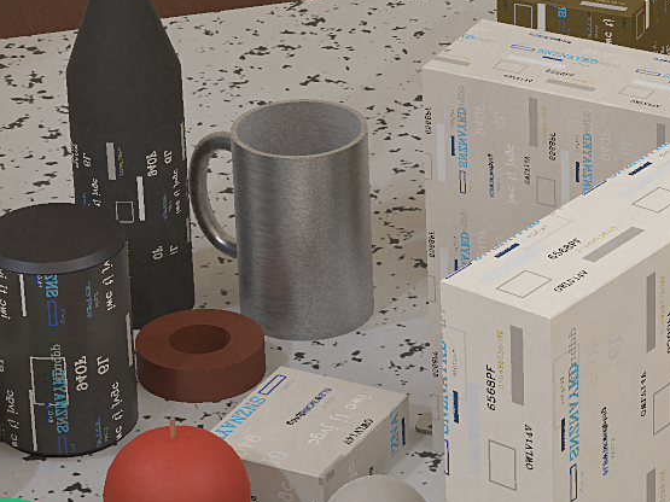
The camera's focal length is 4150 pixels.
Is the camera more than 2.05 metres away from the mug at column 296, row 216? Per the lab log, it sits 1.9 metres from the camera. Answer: no
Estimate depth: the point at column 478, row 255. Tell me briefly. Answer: In camera coordinates, the point at column 478, row 255 has a depth of 1.78 metres.
